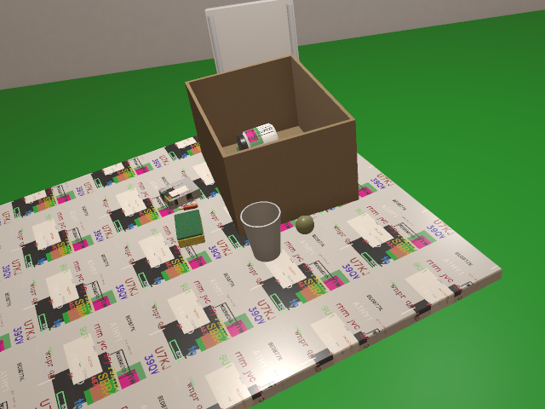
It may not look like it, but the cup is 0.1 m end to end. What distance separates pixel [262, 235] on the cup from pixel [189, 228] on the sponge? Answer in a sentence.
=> It comes to 0.17 m.
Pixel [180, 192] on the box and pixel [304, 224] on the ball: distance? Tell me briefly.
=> Straight line: 0.28 m.
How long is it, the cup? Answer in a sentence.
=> It's 0.1 m long.
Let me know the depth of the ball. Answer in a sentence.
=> That's 1.04 m.
